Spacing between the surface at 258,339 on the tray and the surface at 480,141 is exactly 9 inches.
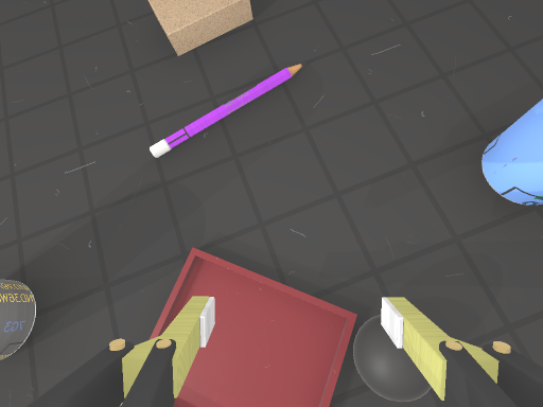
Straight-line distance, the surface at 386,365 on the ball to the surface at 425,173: 6 inches.
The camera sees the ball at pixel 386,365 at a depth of 6 inches.
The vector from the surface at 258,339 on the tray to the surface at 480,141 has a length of 9 inches.
